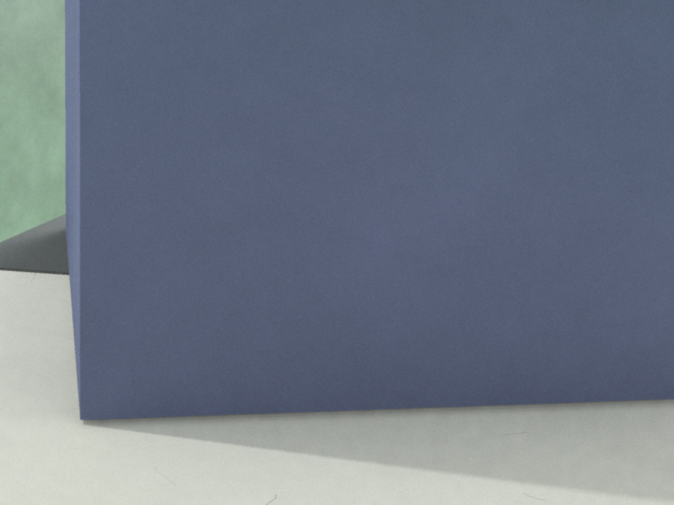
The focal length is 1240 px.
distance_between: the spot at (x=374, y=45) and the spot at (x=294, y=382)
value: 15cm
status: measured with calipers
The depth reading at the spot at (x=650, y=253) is 57.1cm.
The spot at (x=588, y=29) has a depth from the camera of 54.3cm.
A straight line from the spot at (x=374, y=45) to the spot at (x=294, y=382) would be 15cm long.
